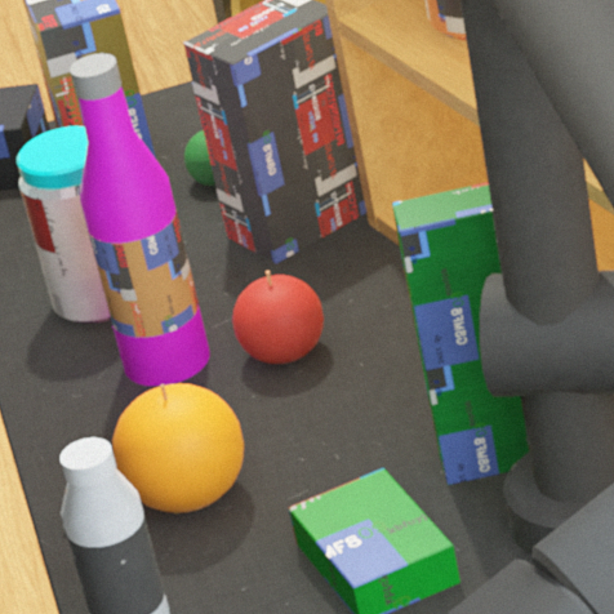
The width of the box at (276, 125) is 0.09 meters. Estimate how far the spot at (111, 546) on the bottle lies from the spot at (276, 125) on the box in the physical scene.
0.39 meters
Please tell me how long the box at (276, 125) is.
0.16 meters
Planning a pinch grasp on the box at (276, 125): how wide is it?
0.09 meters
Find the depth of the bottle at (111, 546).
1.43 meters
